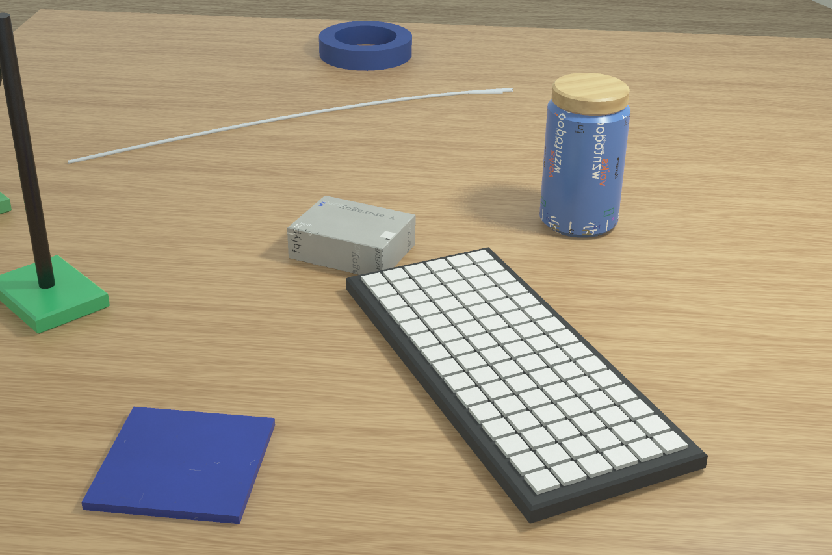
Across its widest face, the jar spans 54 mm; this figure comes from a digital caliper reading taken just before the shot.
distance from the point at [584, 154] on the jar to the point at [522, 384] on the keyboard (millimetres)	202
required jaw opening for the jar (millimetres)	54
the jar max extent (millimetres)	111
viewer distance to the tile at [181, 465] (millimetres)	578
